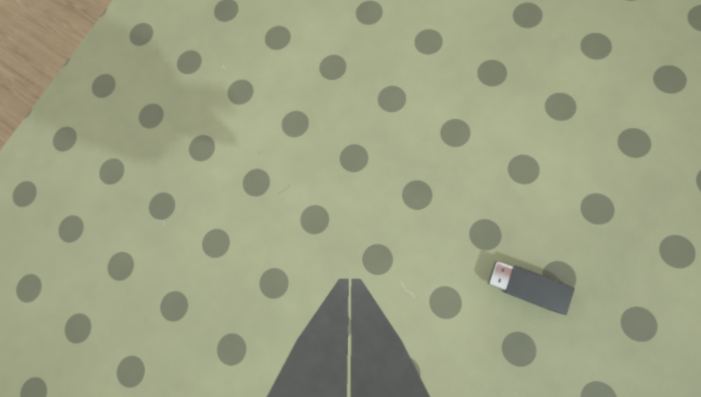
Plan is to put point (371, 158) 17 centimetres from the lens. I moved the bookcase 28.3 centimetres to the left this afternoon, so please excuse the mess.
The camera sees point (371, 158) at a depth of 25.4 centimetres.
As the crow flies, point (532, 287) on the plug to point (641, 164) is 10.2 centimetres.
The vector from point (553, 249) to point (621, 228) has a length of 4.1 centimetres.
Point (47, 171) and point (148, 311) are 13 centimetres apart.
